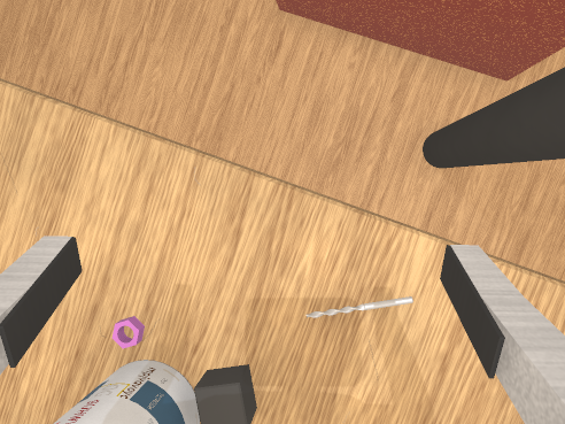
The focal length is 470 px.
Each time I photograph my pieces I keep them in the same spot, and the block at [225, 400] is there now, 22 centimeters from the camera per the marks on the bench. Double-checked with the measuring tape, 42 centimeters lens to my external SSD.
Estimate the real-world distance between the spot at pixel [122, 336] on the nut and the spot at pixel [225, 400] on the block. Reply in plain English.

It comes to 6.6 centimeters.

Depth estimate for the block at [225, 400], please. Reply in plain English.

That's given as 22 centimeters.

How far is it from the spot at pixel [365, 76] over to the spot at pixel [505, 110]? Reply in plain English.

I get 51.1 centimeters.

